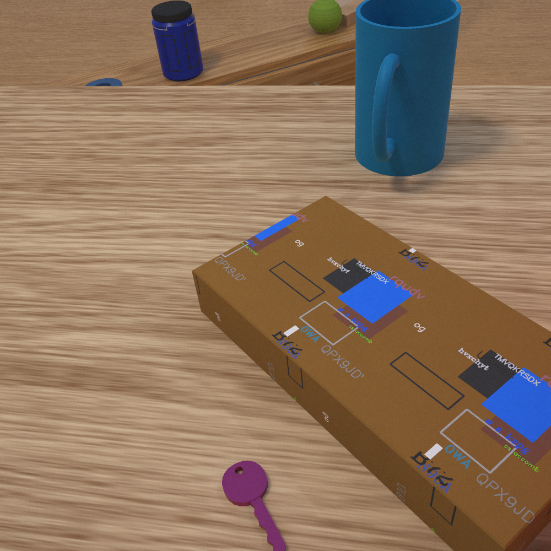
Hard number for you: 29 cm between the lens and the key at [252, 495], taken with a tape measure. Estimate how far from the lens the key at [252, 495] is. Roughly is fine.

The depth is 29 cm.

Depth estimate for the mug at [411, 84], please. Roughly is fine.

43 cm.

